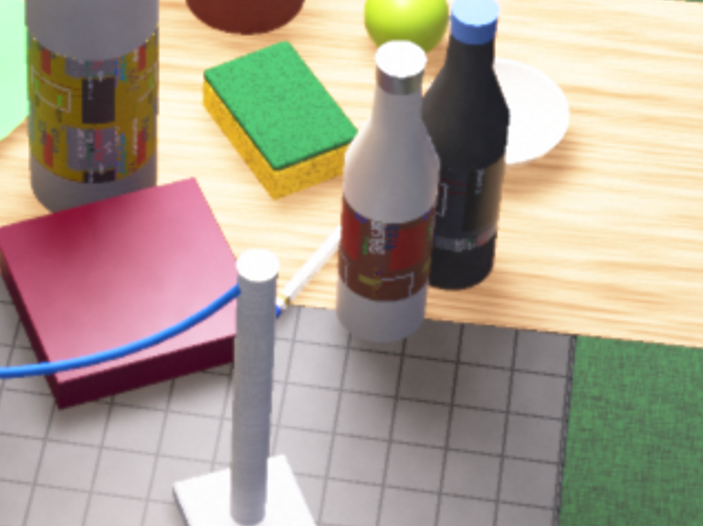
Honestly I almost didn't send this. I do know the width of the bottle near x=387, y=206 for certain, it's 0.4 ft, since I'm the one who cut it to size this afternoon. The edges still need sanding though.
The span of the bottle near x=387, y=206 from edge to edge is 0.4 ft.
